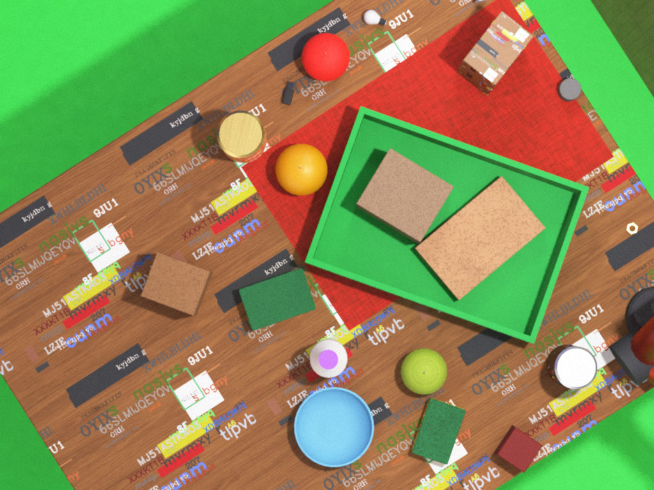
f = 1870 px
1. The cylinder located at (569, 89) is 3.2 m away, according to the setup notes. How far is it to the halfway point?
1.6 m
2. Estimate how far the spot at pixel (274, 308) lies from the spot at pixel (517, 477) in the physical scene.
1 m
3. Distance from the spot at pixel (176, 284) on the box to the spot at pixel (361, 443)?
0.4 m
